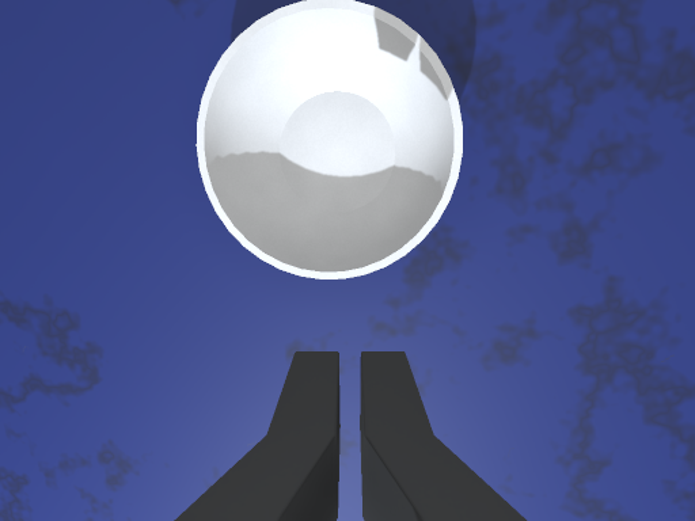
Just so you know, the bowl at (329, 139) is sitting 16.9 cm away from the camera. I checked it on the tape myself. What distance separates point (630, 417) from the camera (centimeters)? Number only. 18.3
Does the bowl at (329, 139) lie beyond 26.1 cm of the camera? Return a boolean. false
